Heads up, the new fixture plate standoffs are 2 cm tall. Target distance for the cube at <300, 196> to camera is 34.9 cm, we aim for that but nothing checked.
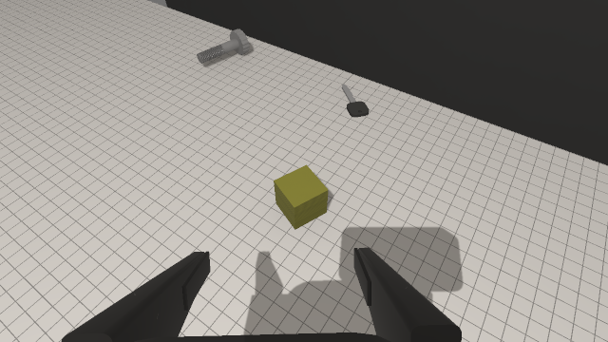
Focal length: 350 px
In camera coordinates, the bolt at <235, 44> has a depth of 41.3 cm.
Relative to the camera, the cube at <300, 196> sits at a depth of 25.1 cm.
